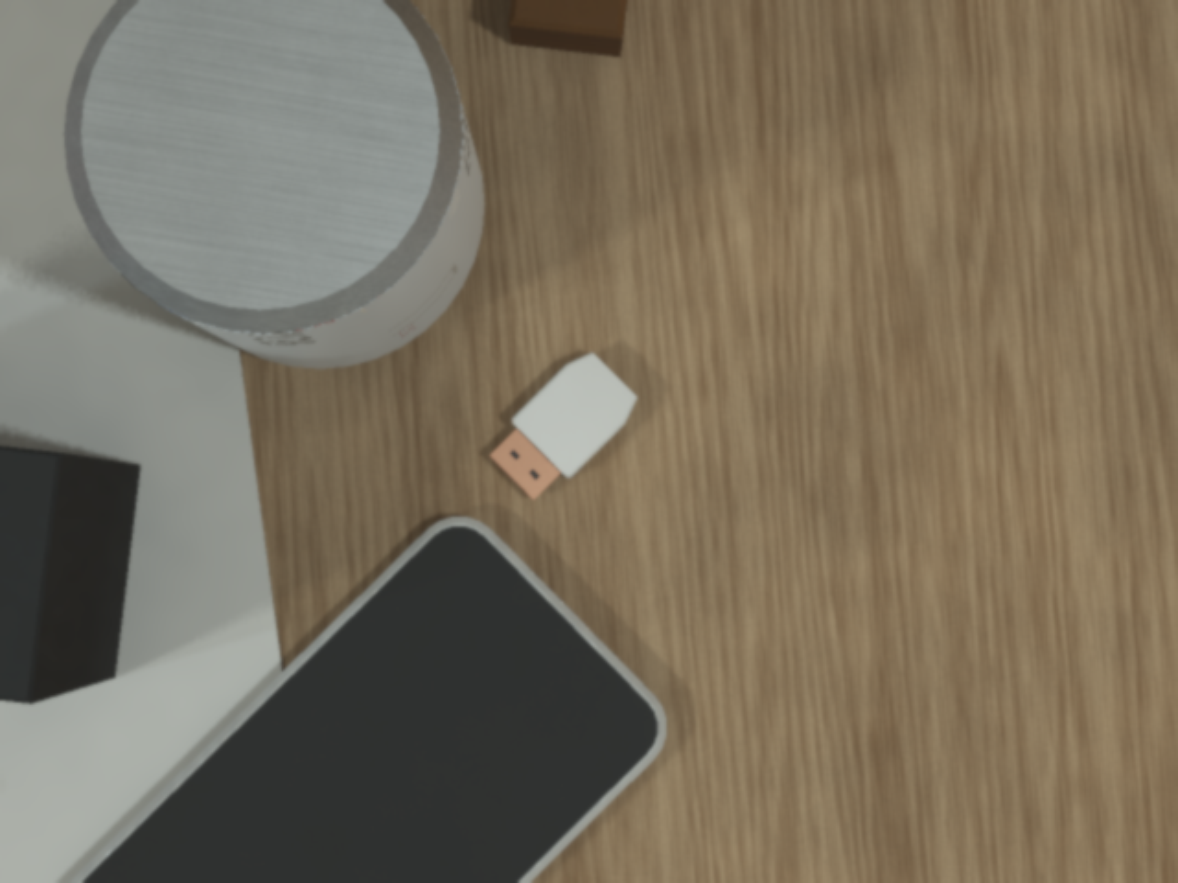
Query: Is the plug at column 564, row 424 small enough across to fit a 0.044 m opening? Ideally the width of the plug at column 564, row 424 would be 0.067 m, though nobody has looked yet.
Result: Yes.
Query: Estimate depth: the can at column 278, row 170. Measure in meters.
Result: 0.467
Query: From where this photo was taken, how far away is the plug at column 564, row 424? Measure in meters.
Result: 0.567
